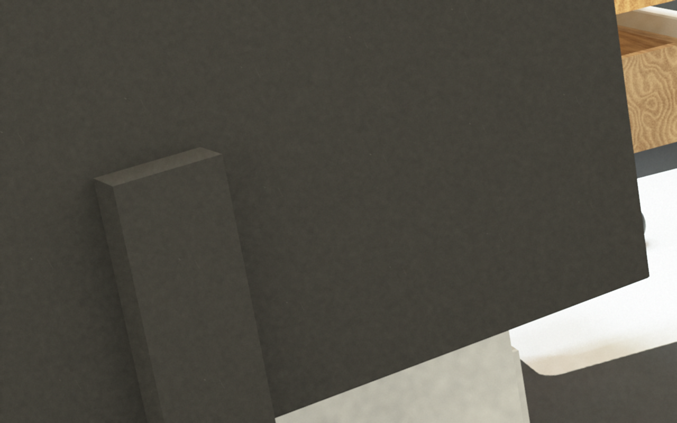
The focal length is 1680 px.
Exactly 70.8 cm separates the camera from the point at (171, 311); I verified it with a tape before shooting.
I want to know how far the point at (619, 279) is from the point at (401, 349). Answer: 13 cm
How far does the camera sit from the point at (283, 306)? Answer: 76.1 cm
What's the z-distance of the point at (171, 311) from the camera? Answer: 70.8 cm
